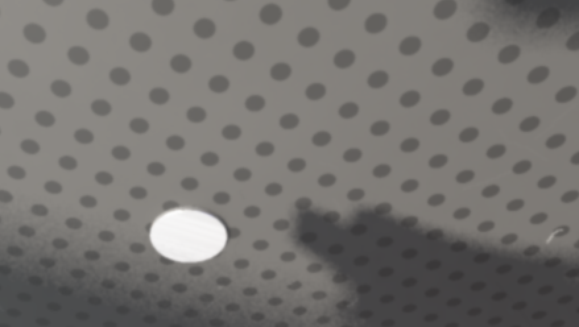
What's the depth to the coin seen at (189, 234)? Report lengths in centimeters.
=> 17.3 cm
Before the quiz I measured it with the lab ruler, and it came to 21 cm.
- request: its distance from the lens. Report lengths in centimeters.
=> 21 cm
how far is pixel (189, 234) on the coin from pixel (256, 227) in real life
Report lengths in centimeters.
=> 2.4 cm
